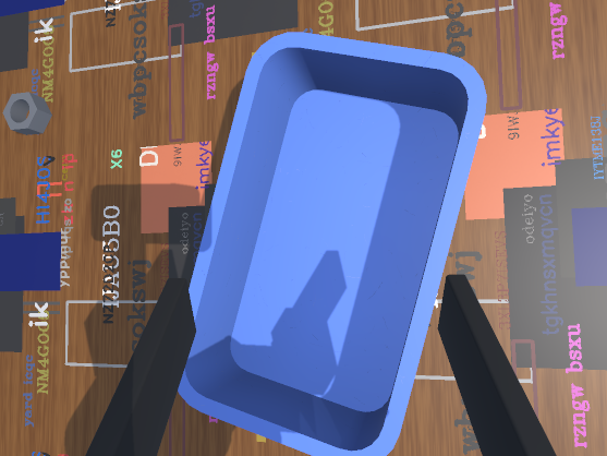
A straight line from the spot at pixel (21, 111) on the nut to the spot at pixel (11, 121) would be 1 cm long.
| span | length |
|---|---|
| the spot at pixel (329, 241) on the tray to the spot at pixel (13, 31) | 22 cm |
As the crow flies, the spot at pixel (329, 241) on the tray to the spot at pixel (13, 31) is 22 cm.
